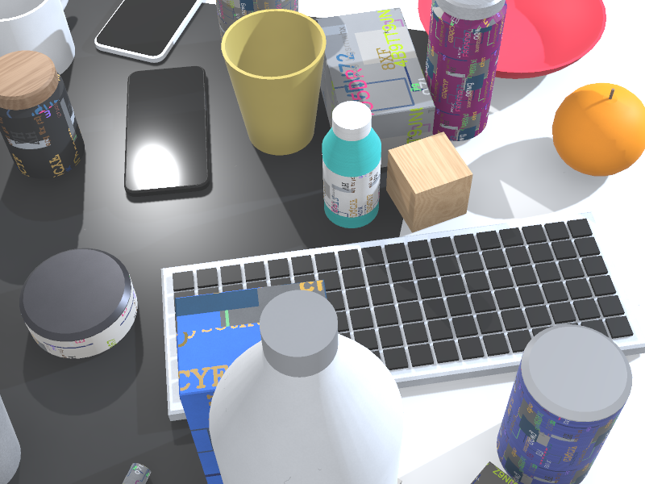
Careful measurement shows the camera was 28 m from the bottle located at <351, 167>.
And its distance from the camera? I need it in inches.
About 28 in, going by the photo. Is 28 m a typo?
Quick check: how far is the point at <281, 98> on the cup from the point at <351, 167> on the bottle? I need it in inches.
Approx. 4 in.
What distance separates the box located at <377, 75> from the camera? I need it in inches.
Approx. 31 in.
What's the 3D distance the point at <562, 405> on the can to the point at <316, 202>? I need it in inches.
Approx. 13 in.
